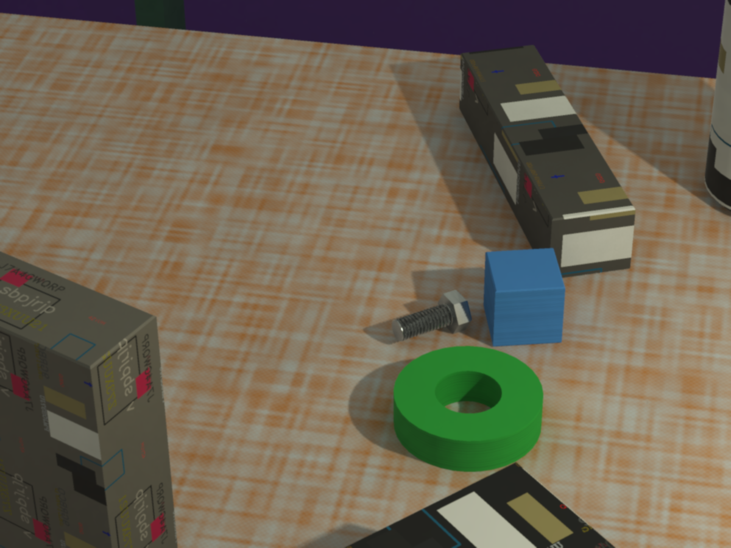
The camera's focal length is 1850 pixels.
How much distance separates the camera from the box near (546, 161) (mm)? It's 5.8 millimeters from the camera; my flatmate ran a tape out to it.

Roughly 1009 millimeters. The 5.8 millimeters figure must have the wrong number or unit.

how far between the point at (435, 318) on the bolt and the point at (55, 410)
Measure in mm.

287 millimeters

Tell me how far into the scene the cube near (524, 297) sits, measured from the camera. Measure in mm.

923 millimeters

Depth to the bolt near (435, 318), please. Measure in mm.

939 millimeters

